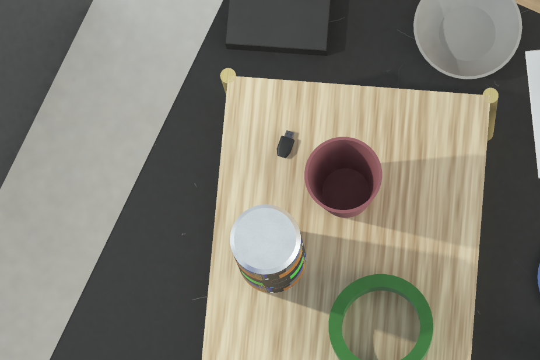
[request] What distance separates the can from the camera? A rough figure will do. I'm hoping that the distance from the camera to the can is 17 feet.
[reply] 8 feet, roughly.
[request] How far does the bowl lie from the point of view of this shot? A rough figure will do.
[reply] Around 9 feet.
